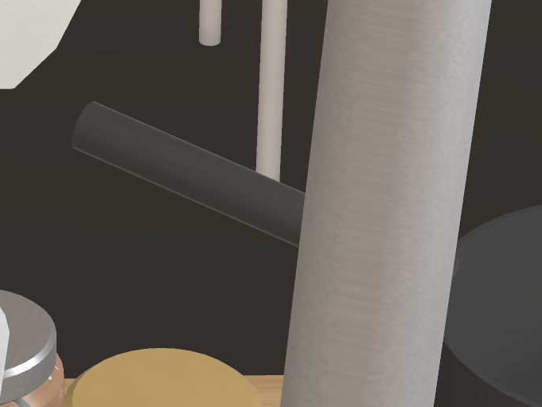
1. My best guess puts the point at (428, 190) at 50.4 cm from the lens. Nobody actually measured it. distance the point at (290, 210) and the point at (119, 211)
Roughly 186.5 cm
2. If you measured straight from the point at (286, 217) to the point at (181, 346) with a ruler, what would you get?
Roughly 164 cm
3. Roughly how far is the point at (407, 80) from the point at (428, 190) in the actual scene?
Roughly 3.5 cm
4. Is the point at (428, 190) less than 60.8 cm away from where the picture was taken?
Nope
